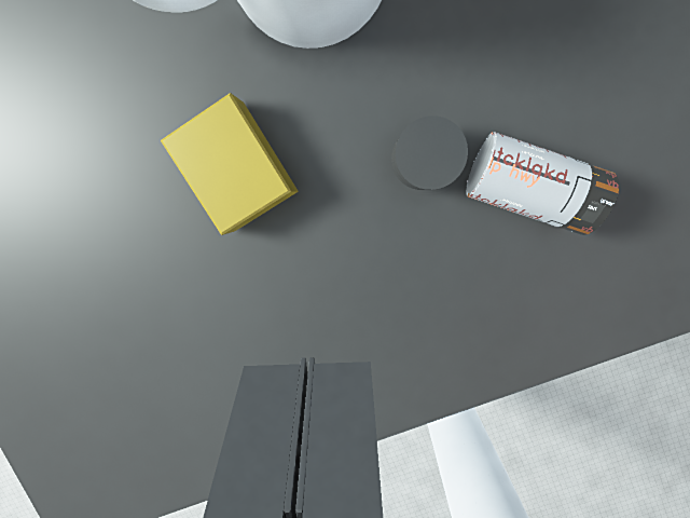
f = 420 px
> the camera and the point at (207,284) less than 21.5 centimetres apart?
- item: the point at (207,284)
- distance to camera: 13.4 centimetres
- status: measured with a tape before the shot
Yep.
